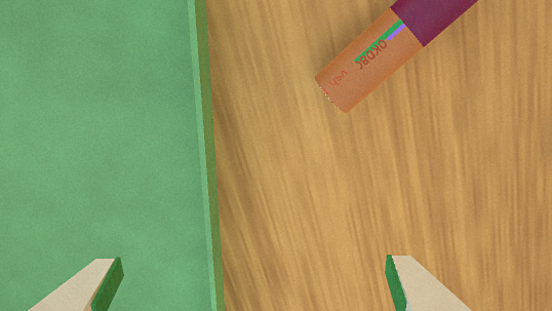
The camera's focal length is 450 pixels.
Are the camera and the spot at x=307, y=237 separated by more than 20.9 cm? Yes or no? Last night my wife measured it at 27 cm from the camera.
Yes
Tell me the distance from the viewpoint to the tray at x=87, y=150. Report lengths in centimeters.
24.6
